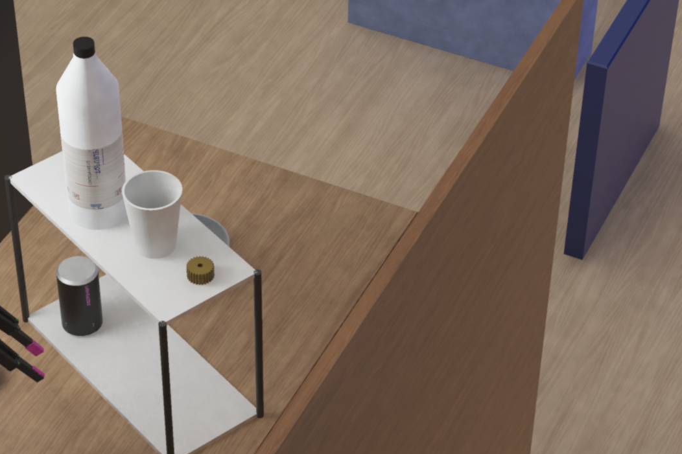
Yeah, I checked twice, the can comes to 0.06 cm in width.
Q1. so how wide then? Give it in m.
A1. Roughly 0.06 meters. The 0.06 cm figure must have the wrong number or unit.

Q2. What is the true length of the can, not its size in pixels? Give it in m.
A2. 0.13 meters.

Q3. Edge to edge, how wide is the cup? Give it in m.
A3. 0.07 meters.

